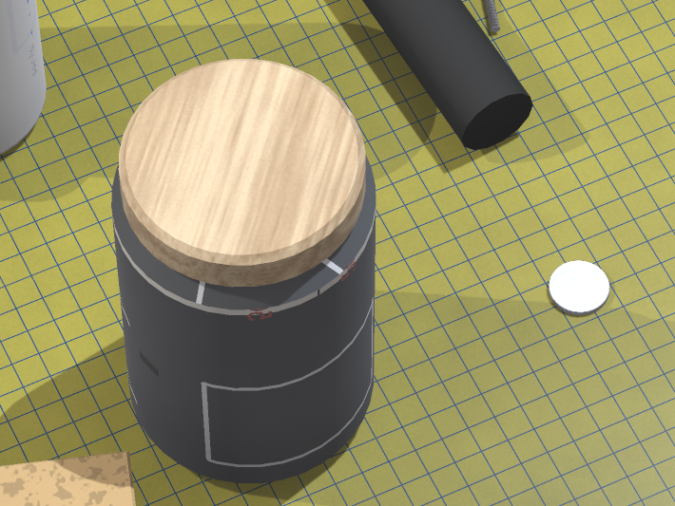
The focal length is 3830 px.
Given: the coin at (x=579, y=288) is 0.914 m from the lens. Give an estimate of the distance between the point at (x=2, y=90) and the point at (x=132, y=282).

About 0.098 m.

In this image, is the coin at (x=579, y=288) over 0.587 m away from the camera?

Yep.

